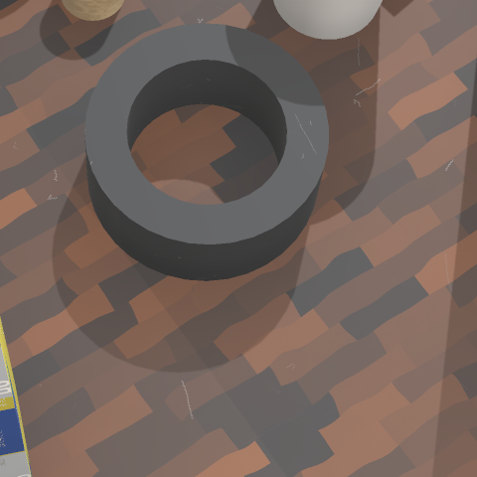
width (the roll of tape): 11.4cm
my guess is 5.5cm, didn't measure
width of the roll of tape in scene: 11.4cm
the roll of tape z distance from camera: 83.9cm
